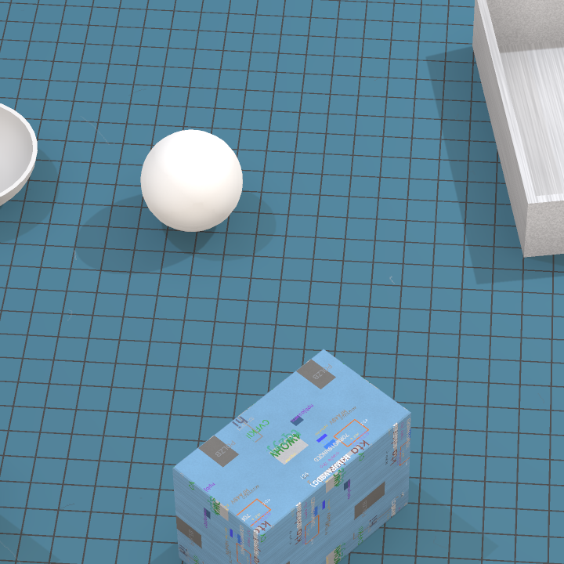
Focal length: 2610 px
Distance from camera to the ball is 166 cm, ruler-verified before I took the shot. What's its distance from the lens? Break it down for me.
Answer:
Distance ~ 166.0 cm (as stated)
Answer: 166.0 cm
